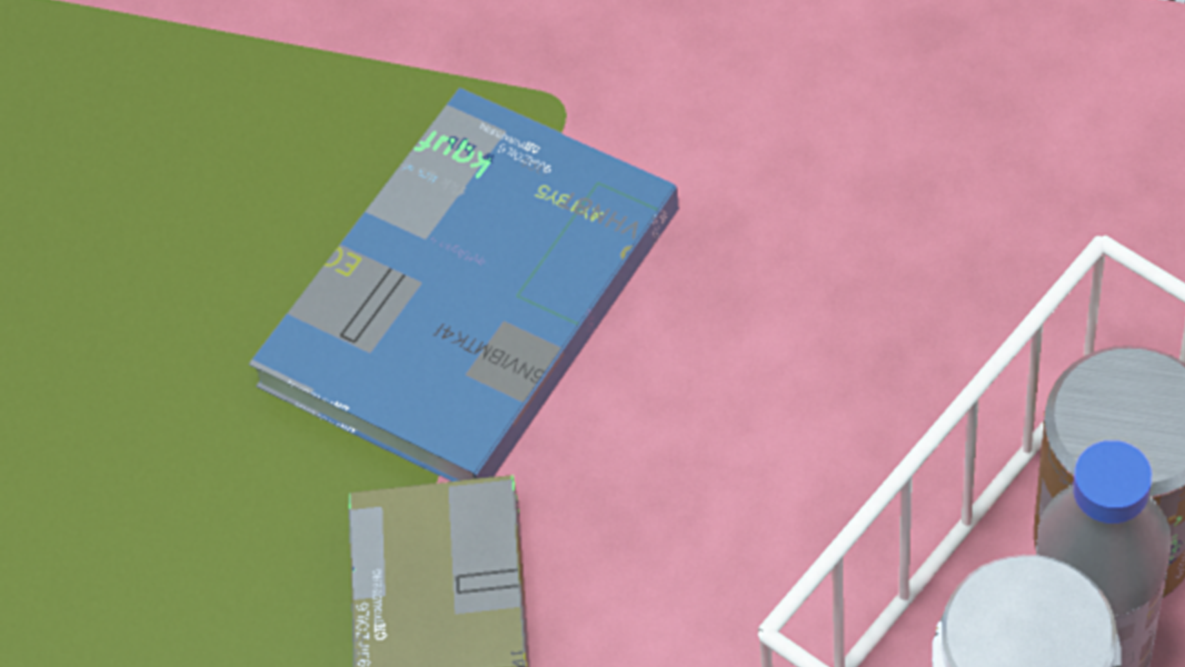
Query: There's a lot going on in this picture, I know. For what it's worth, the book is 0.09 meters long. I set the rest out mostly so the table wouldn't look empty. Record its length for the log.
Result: The true length of the book, not its pixel size, is 0.09 meters.
